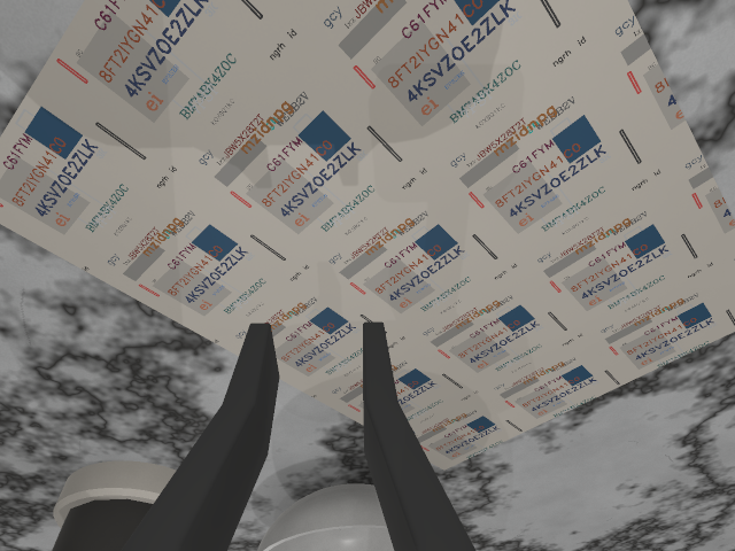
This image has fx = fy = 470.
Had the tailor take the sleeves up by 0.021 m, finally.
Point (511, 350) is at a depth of 0.242 m.
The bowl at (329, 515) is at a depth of 0.275 m.
